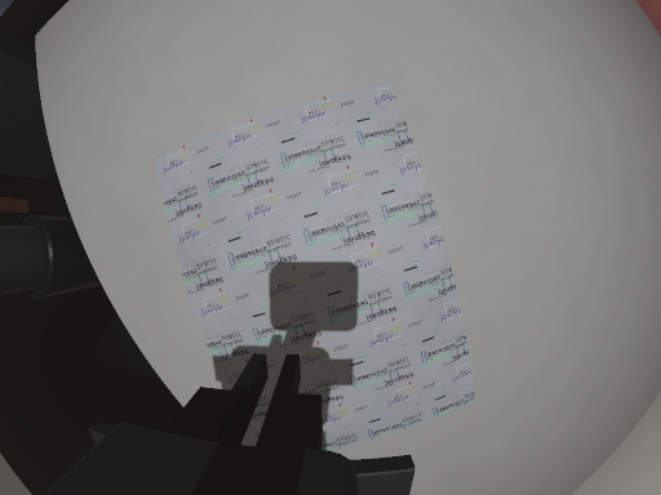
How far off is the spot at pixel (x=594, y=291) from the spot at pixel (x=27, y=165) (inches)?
76.5
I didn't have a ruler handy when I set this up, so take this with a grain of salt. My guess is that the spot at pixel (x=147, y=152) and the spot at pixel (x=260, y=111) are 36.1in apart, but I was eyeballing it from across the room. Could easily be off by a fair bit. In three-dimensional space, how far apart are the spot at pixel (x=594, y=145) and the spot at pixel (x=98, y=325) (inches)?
69.6
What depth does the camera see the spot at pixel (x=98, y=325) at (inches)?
43.1
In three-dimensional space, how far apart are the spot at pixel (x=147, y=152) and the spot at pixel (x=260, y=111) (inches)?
4.2
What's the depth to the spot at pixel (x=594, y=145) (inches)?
8.7
